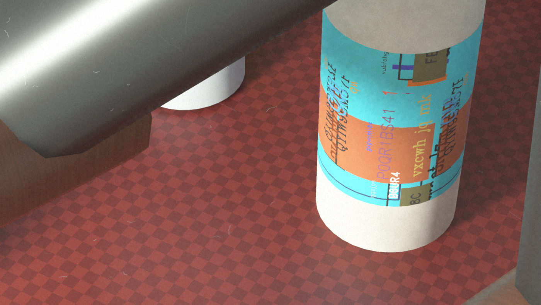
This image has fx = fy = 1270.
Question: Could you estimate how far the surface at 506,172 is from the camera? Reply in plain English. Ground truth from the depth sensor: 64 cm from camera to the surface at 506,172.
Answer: That's 64 cm.

